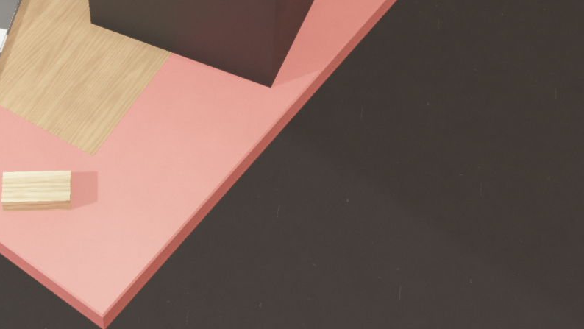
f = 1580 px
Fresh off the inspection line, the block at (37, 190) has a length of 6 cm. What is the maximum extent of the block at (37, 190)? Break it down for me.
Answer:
Actual span: about 6.0 cm (as stated)
There's nothing to calculate: the length is 6.0 cm.
